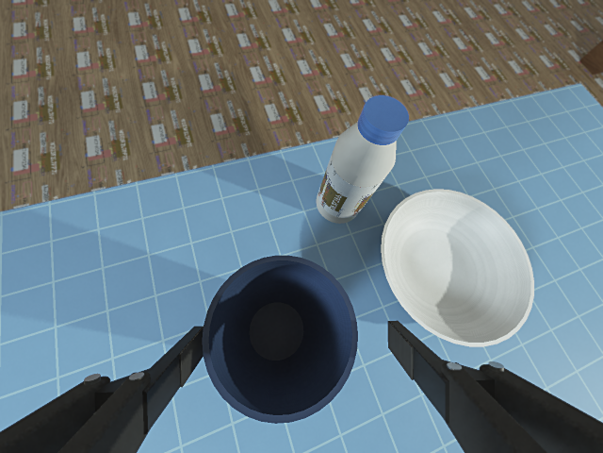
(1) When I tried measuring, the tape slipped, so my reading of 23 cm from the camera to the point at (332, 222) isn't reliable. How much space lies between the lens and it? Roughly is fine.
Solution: The camera is 28 cm from the point at (332, 222).
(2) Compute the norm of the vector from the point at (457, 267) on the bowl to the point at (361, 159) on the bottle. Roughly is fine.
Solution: The distance is about 17 cm.
